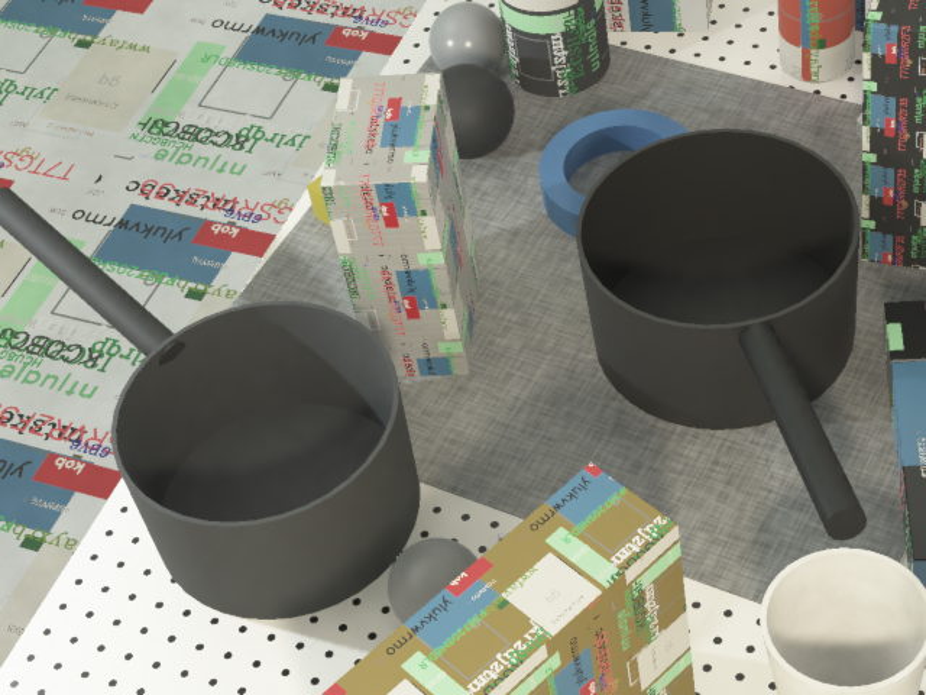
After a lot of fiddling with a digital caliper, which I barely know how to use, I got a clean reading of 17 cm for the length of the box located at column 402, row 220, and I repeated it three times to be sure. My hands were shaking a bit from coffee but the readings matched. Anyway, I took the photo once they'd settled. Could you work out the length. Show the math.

True size ≈ 17.0 cm, as given
There's nothing to calculate: the length is 17.0 cm.
